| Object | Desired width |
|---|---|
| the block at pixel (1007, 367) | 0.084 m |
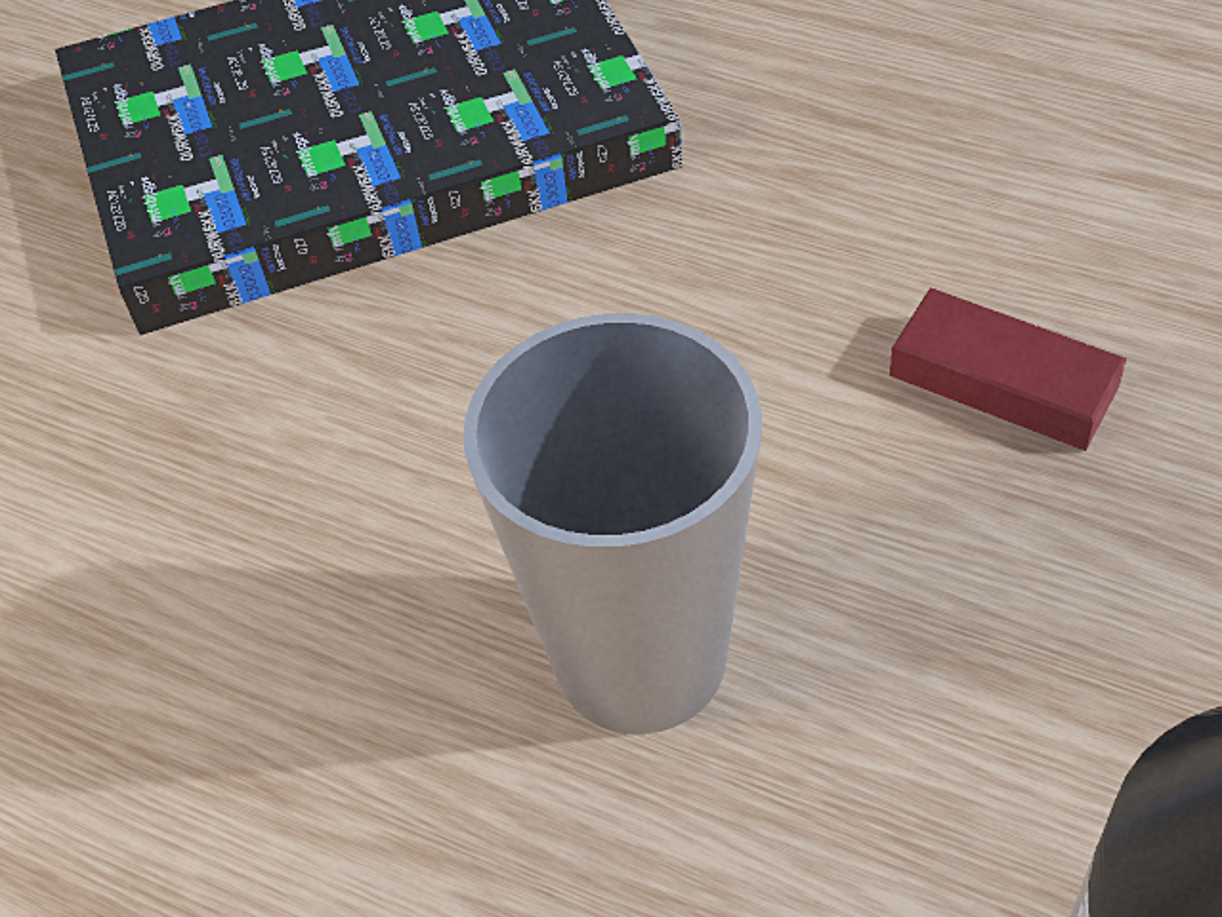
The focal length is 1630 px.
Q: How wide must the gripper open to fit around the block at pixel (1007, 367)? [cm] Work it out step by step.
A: Depth ≈ 48.9 cm
Edges: (987, 413), (1022, 322)
Size in the image = √((1022 − 987)² + (413 − 322)²) = 97 px
Physical size = depth × size in the image / focal length = 48.9 × 97 / 1630 = 2.9 cm
